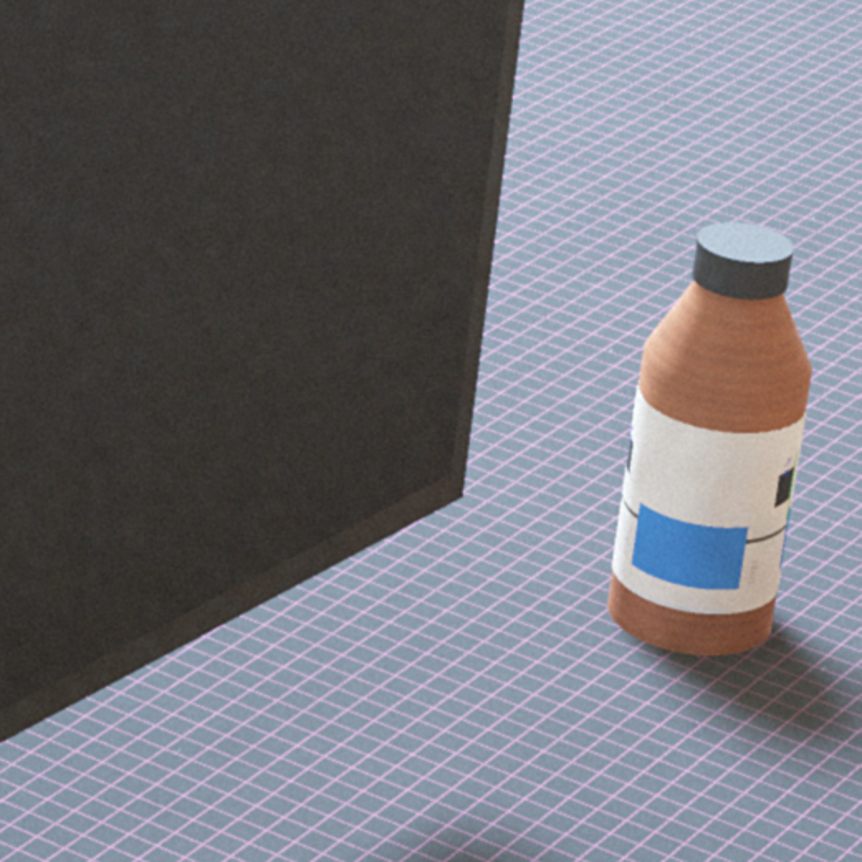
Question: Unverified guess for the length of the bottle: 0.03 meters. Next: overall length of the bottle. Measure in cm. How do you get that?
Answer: Distance from the camera ≈ 146.3 cm
Edges: (684, 652), (748, 223)
Size in pixels = sqrt((748 - 684)^2 + (652 - 223)^2) = 434 px
Focal length ≈ 4630 px
True size = distance from the camera * size in pixels / focal length = 146.3 * 434 / 4630 = 13.7 cm
